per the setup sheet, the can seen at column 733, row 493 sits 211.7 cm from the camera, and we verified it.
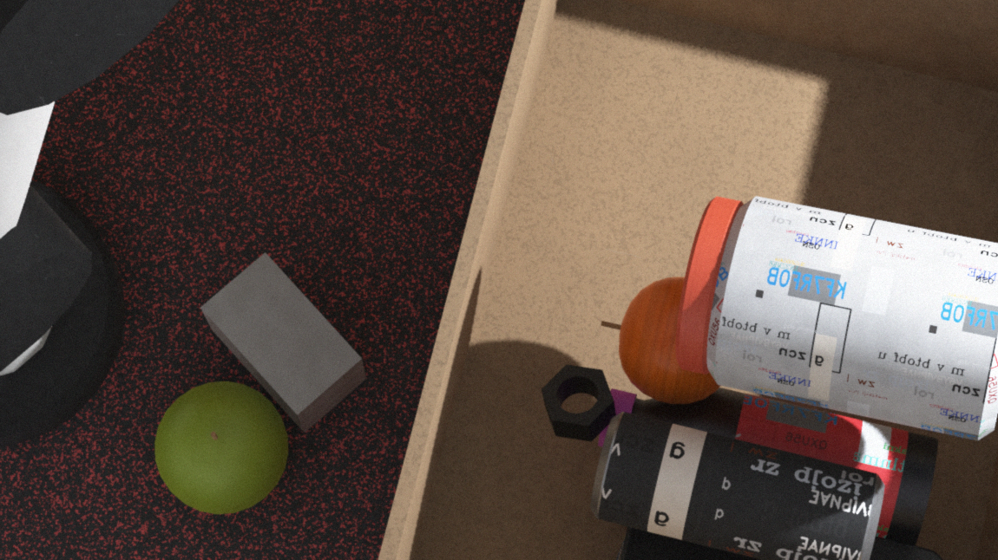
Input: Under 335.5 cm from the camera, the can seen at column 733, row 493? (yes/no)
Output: Yes.
